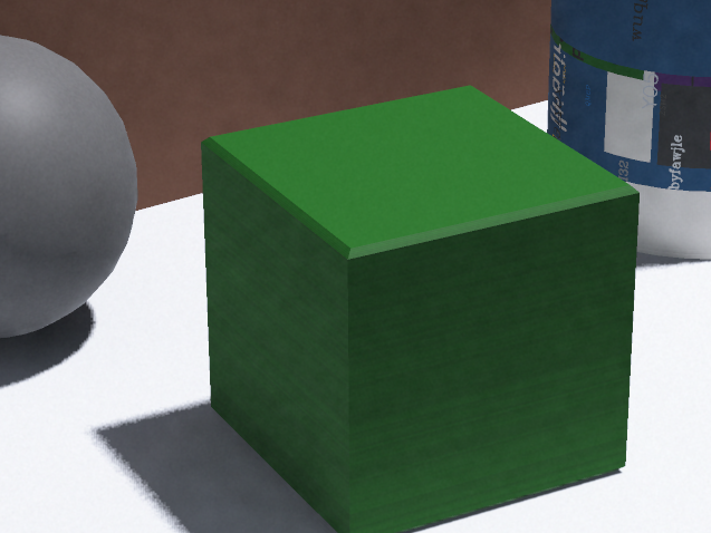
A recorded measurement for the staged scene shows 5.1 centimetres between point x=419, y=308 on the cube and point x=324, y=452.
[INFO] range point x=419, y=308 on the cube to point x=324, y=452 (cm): 5.1
